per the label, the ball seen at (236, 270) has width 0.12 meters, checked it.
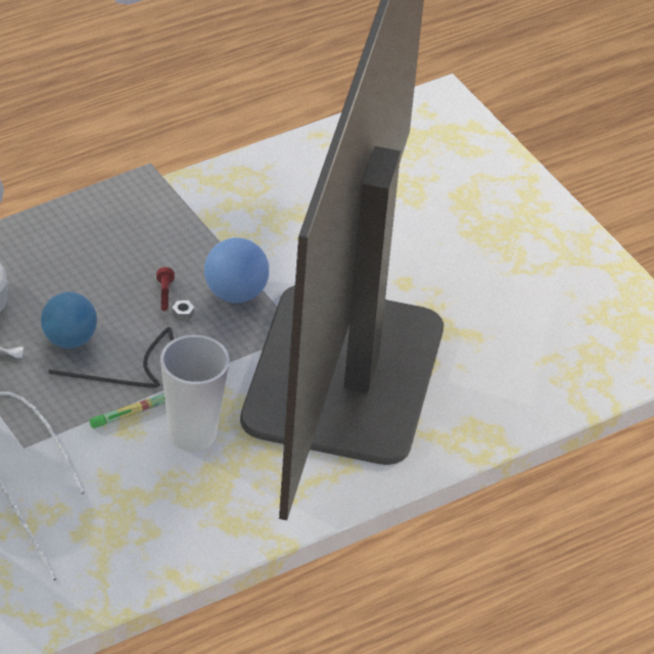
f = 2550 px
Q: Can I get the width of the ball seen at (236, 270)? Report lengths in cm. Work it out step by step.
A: True size ≈ 12.0 cm (as stated)
There's nothing to calculate: the width is 12.0 cm.
